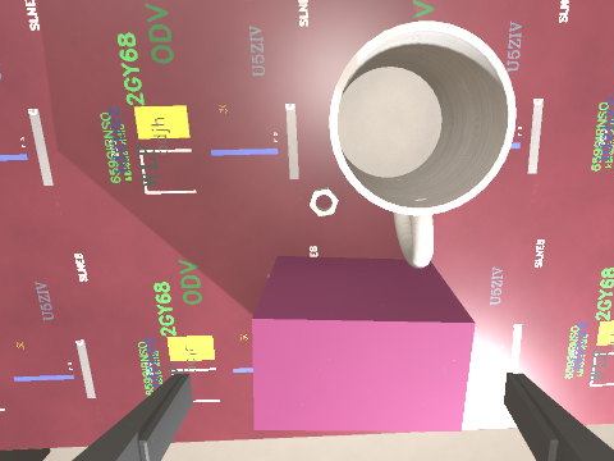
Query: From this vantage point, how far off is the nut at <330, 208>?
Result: 258 millimetres
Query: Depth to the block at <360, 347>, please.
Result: 190 millimetres
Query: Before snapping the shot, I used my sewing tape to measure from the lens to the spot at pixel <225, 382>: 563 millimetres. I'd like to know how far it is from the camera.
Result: 563 millimetres
